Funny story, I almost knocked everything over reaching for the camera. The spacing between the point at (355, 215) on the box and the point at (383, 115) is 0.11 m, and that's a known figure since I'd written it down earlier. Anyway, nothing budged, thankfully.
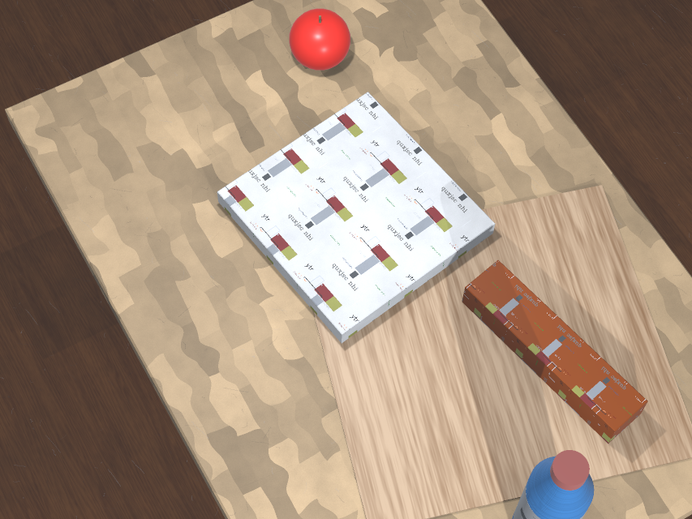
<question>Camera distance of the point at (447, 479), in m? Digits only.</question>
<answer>1.165</answer>
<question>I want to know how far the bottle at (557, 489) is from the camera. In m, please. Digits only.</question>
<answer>1.029</answer>
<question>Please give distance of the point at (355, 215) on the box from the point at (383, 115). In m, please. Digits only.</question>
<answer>0.11</answer>
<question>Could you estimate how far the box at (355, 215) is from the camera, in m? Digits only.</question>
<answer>1.257</answer>
